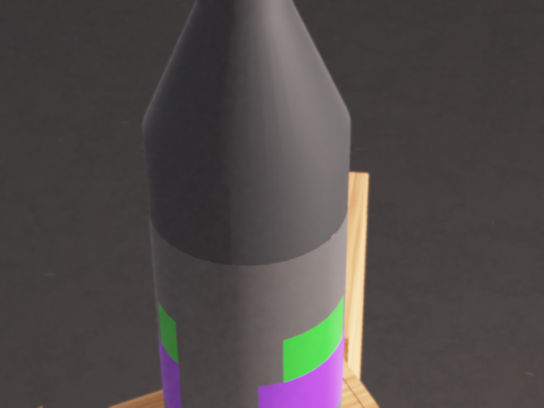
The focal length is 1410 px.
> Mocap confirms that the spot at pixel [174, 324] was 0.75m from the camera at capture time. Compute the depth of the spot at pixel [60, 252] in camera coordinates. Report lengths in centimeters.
214.3
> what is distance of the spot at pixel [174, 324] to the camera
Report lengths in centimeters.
75
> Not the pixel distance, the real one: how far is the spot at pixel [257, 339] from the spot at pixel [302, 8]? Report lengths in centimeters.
203.1
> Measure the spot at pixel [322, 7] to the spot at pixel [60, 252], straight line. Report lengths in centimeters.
84.3
